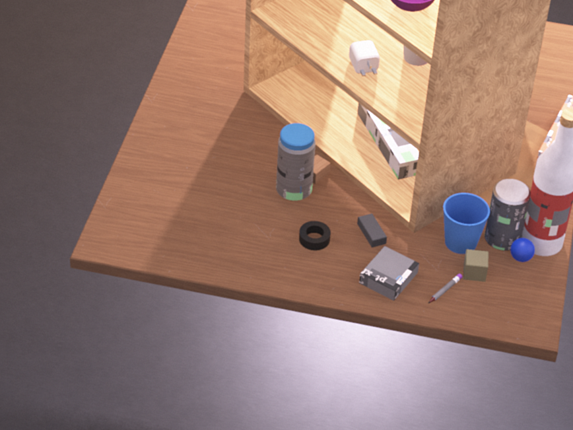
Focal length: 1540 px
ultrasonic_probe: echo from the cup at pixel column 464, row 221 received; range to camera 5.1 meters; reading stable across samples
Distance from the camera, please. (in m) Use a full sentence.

Relative to the camera, the cup at pixel column 464, row 221 sits at a depth of 5.1 meters.

